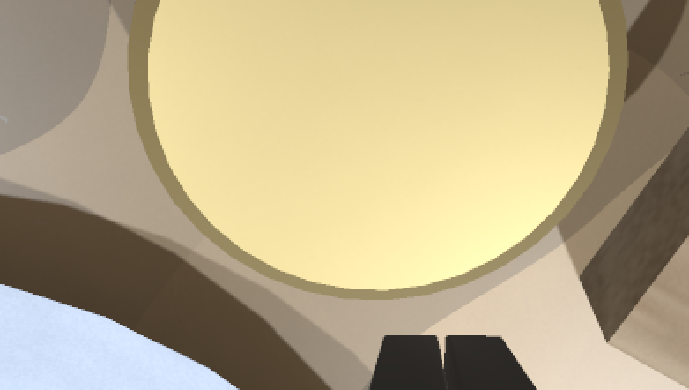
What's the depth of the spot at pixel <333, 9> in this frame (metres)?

0.205 m

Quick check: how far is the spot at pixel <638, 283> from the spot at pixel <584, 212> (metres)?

0.025 m

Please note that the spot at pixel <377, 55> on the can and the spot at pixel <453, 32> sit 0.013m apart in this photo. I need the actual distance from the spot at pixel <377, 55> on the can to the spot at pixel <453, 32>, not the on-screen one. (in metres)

0.013 m

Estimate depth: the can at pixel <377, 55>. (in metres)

0.208 m

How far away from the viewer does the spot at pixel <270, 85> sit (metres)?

0.21 m

